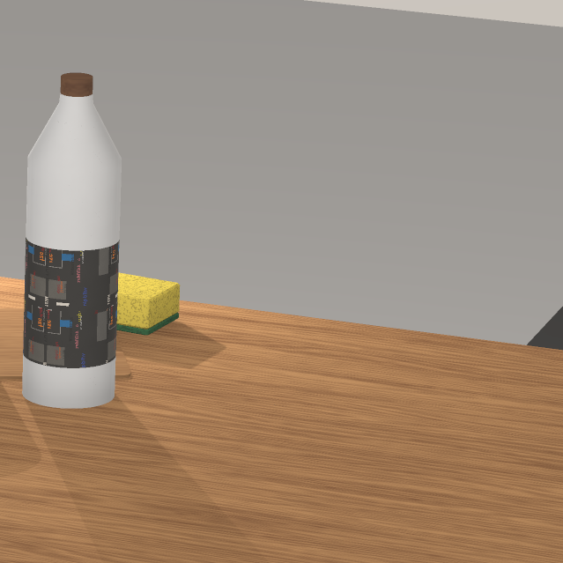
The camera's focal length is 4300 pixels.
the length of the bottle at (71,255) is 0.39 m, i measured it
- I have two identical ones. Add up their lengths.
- It works out to 0.78 m.
